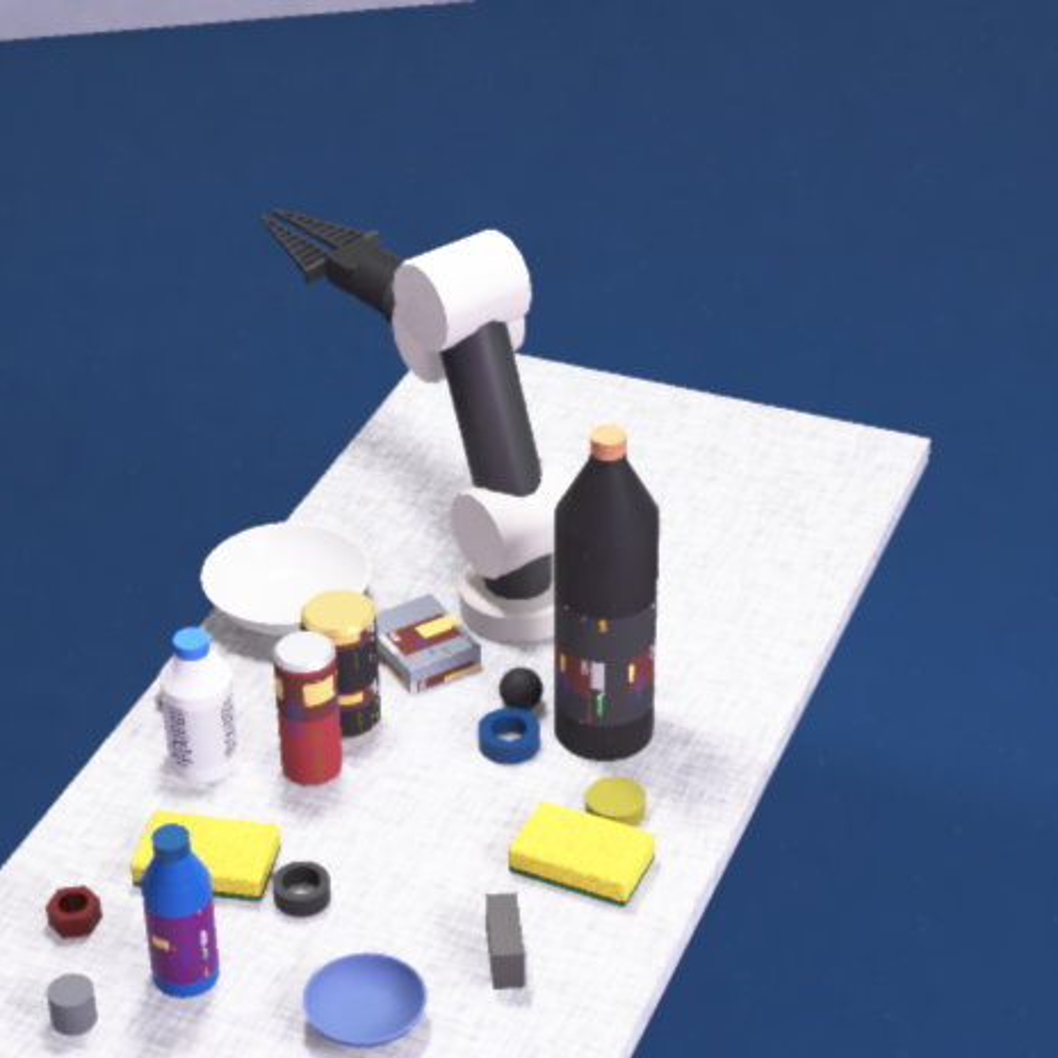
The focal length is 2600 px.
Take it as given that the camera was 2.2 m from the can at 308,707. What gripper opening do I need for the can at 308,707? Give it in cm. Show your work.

Distance ≈ 220.0 cm, as given
Opposite edges: (276, 711), (338, 706)
Size in pixels = √((338 − 276)² + (711 − 706)²) = 62 px
Physical size = distance × size in pixels ÷ focal length = 220.0 × 62 ÷ 2600 = 5.2 cm
